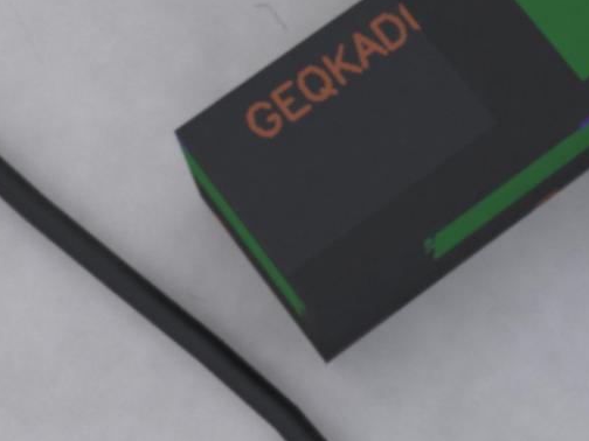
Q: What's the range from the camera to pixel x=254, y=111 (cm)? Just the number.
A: 30.1
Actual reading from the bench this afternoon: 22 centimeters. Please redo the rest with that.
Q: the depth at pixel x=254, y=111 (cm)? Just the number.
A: 22
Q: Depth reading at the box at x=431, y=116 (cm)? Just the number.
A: 21.9
